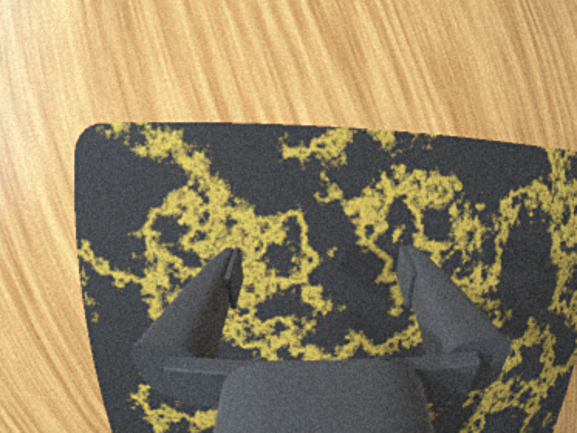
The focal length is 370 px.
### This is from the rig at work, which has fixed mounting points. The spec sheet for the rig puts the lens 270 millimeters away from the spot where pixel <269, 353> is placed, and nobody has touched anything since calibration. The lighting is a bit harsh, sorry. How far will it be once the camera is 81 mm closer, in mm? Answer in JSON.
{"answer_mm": 189}

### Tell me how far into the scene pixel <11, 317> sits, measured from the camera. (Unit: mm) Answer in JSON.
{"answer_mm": 242}

